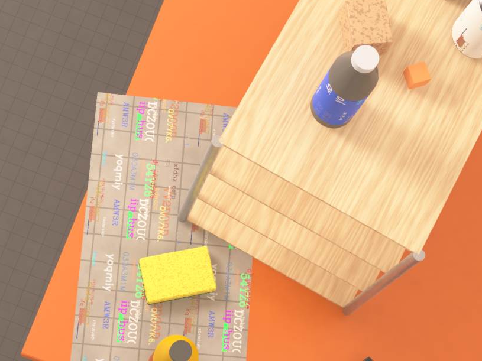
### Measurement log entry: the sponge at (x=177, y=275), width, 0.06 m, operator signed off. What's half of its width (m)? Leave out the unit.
0.03

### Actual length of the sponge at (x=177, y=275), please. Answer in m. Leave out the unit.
0.09

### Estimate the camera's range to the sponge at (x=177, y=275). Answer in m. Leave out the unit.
1.76

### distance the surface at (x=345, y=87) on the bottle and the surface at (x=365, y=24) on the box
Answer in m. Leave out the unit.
0.13

